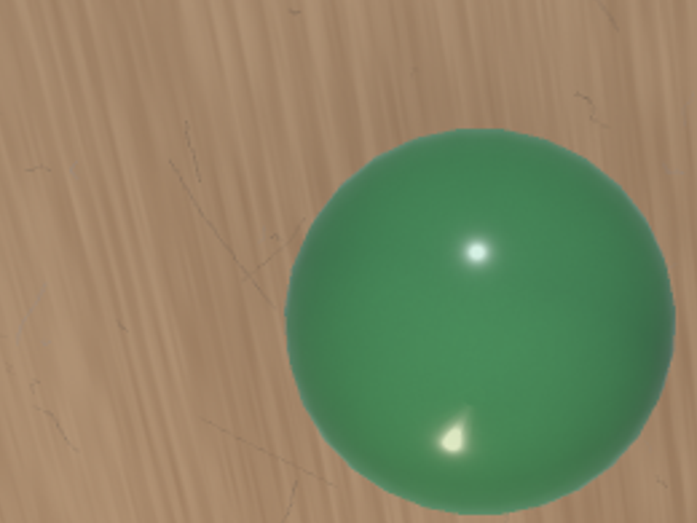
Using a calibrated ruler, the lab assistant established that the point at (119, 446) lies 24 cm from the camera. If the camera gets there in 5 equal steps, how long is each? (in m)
0.048m
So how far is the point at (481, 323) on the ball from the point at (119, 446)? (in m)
0.089m
